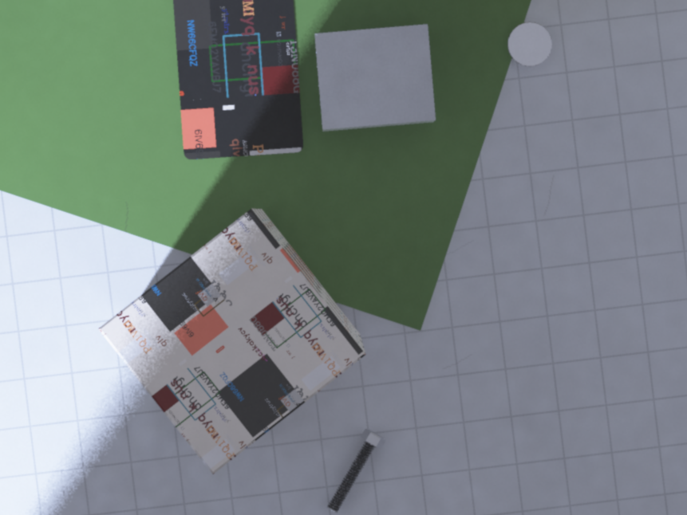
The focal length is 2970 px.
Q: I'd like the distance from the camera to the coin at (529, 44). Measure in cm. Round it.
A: 134 centimetres
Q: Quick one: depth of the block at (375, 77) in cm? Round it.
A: 131 centimetres
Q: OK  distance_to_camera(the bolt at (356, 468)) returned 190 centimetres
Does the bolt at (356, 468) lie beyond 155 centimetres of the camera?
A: yes
